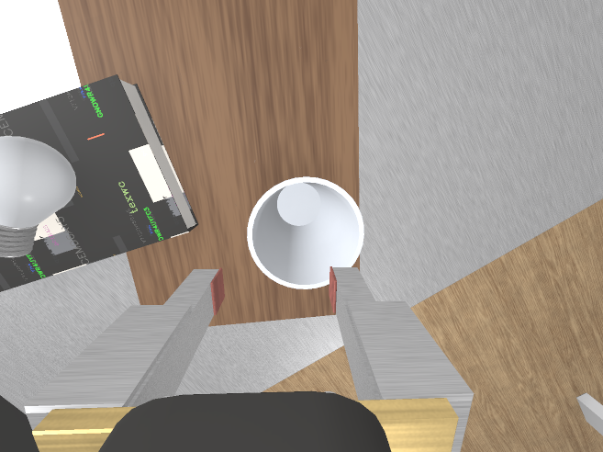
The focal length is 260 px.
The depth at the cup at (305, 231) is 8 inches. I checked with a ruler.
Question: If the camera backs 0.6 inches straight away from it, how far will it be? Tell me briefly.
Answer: Going by the figure you gave, it's 8.6 inches.

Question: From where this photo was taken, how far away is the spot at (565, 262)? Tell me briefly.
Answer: That's 33 inches.

